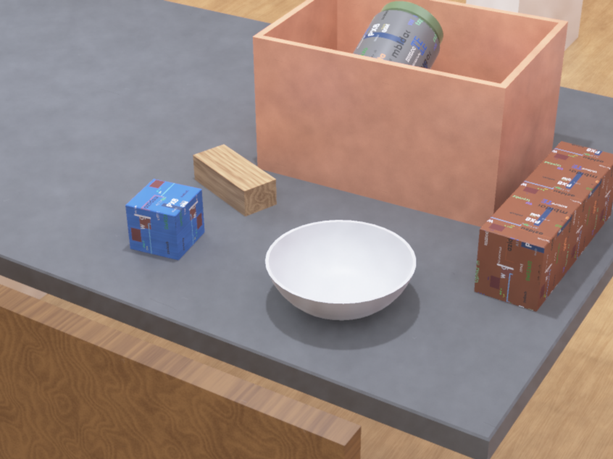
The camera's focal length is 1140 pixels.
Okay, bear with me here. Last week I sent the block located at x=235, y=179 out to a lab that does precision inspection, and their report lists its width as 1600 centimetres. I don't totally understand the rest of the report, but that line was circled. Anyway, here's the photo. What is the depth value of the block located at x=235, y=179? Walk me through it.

1600 centimetres can't be right, so I'll go by the picture.
Actual size ≈ 5.5 cm
Endpoints: (221, 199), (247, 160)
Size in pixels = √((247 - 221)² + (199 - 160)²) = 47 px
Distance from the camera = focal length · actual size / size in pixels = 1140 · 5.5 / 47 = 133.4 cm
